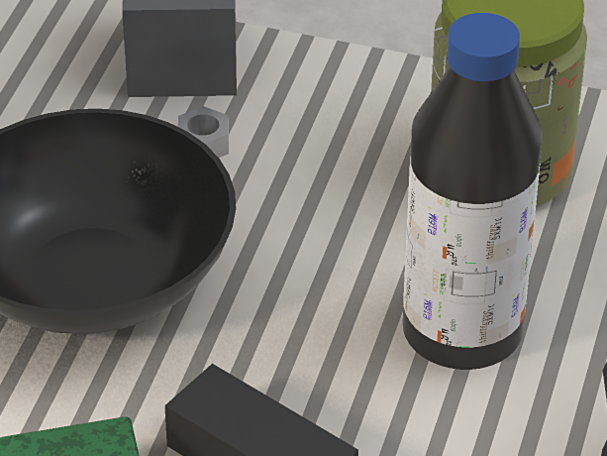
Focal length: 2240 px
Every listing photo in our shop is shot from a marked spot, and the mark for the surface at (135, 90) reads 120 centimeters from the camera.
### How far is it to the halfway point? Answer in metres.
0.6 m

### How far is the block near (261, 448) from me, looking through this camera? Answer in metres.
0.985 m

